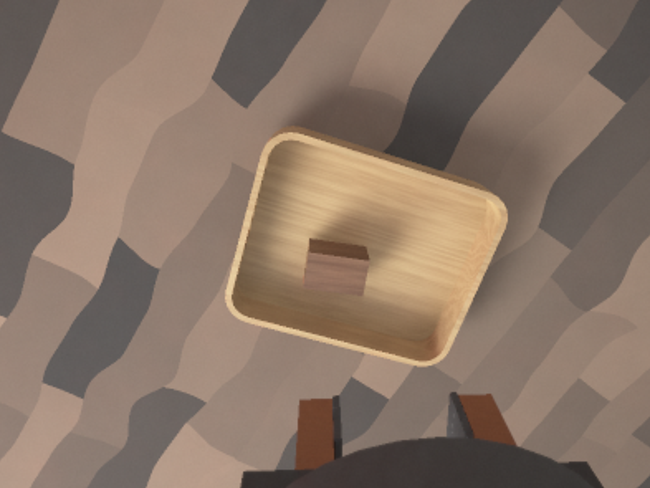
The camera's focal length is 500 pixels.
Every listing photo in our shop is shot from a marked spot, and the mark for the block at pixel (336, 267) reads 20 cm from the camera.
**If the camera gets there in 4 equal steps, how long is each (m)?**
0.05

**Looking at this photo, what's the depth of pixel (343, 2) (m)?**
0.186

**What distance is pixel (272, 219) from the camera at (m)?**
0.211

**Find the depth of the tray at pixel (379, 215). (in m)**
0.211

